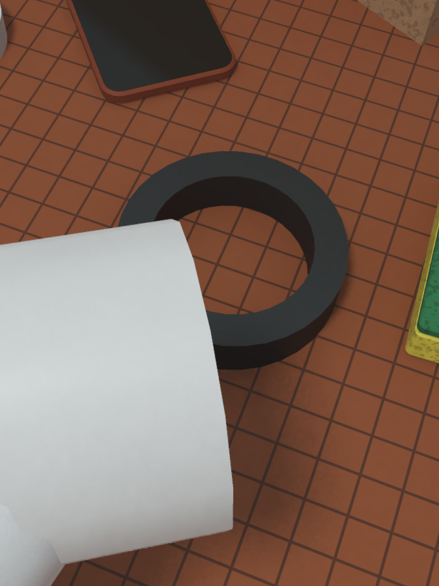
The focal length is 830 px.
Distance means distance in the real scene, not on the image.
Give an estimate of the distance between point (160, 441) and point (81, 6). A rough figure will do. 37 cm
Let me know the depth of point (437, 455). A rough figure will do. 36 cm
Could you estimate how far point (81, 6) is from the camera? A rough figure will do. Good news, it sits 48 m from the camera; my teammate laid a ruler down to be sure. About 48 cm, going by the photo. Is 48 m a typo?
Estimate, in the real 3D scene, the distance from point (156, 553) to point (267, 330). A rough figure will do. 10 cm
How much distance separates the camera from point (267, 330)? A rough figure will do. 36 cm
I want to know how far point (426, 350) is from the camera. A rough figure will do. 37 cm
